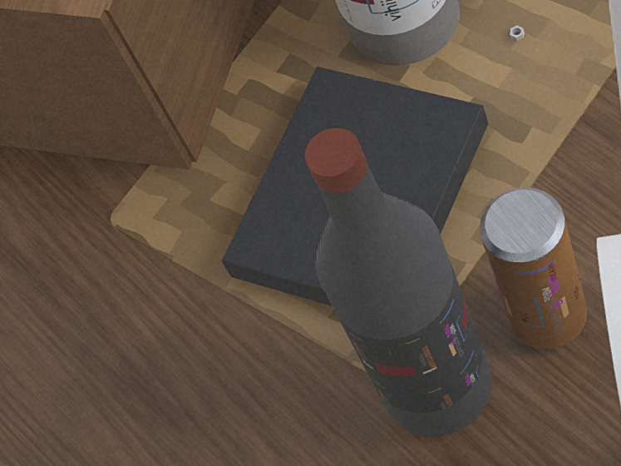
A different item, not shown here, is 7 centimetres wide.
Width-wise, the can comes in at 5 centimetres.
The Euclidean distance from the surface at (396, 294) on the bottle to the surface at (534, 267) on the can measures 11 centimetres.
